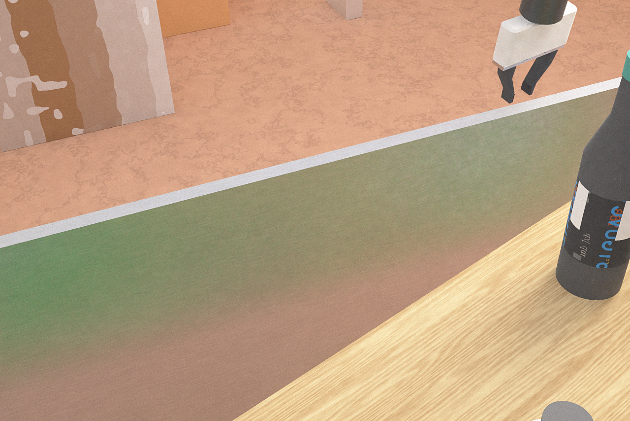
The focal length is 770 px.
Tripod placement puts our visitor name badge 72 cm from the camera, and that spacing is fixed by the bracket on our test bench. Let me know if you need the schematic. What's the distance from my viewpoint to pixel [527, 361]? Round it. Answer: 65 cm
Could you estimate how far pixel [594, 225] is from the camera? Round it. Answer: 65 cm
